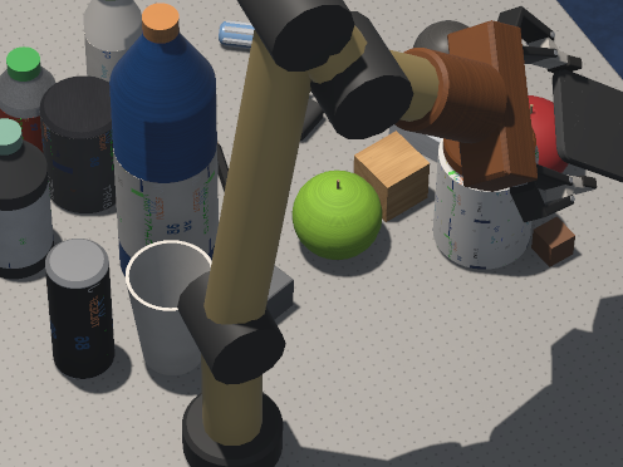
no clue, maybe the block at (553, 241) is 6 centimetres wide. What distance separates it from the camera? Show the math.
True size ≈ 3.6 cm
Opposite edges: (537, 254), (568, 229)
Size in the image = √((568 − 537)² + (254 − 229)²) = 40 px
Focal length ≈ 2970 px
Depth = focal length × true size / size in the image = 2970 × 3.6 / 40 = 267.3 cm
